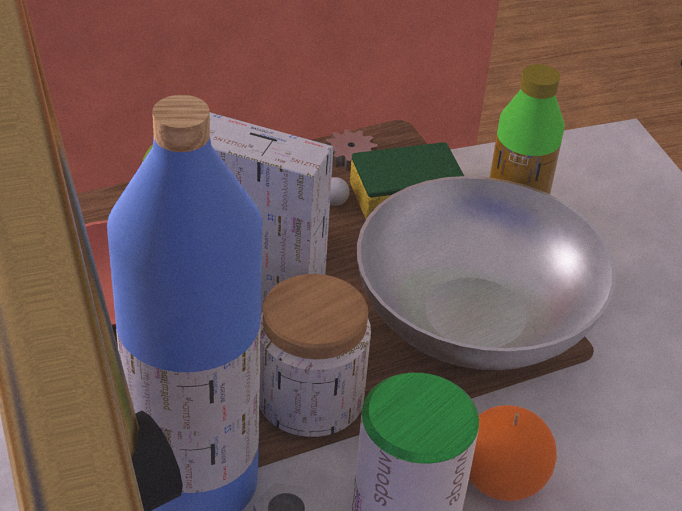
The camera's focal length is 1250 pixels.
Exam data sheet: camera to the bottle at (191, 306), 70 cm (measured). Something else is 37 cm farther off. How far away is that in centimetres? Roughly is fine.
That comes to 107 cm.
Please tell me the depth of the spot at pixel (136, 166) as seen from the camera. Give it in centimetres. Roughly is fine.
The depth is 149 cm.
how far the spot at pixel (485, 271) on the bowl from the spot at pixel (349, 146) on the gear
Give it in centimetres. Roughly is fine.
It comes to 19 cm.
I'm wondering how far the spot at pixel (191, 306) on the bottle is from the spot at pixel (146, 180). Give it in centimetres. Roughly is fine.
I get 8 cm.
